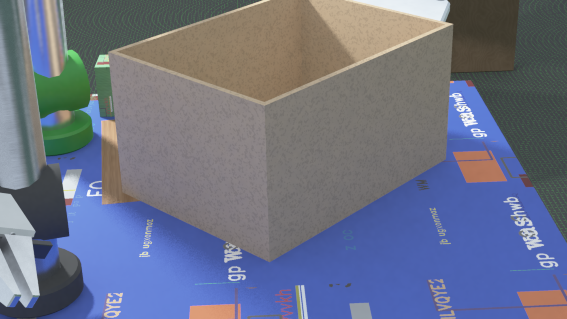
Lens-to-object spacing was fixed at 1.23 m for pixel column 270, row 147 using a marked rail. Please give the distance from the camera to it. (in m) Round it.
1.23 m
